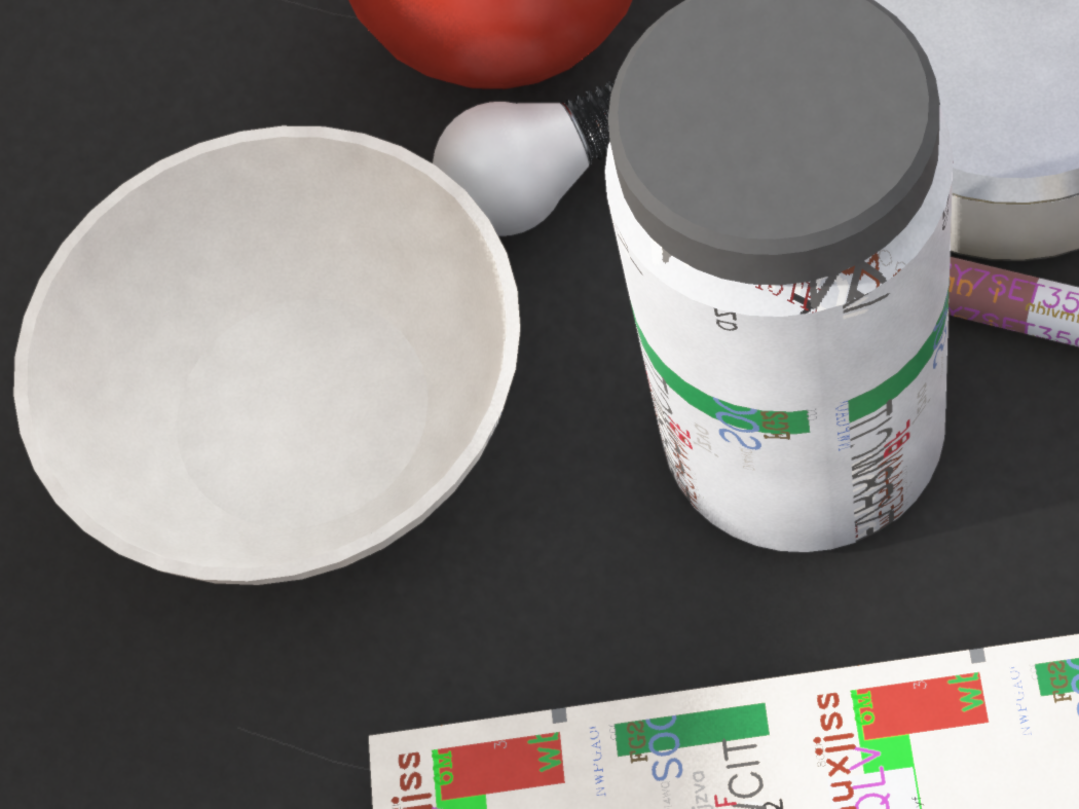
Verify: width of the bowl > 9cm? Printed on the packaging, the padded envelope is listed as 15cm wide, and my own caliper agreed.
Yep.
